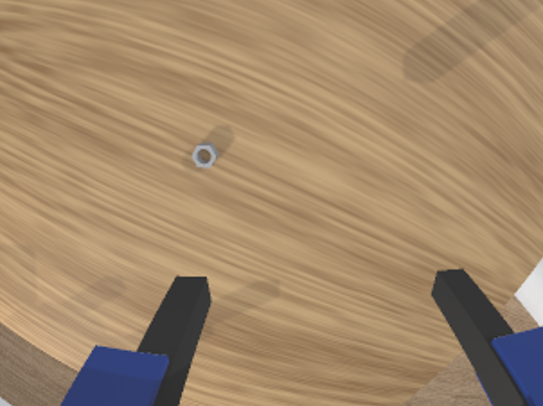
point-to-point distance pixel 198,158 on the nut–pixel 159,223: 1.6 inches
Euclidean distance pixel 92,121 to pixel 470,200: 7.5 inches
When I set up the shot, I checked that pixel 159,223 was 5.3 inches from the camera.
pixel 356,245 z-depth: 5.2 inches
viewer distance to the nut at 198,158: 4.7 inches
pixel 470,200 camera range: 4.8 inches
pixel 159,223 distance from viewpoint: 5.3 inches
